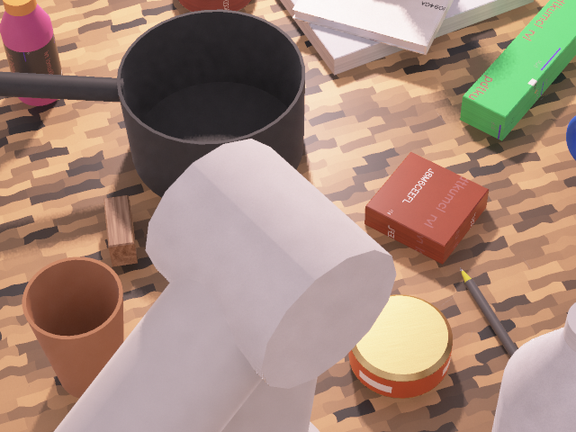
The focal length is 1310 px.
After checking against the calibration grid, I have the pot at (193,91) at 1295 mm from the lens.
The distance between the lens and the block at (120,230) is 1154 mm.
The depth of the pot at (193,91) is 1295 mm.
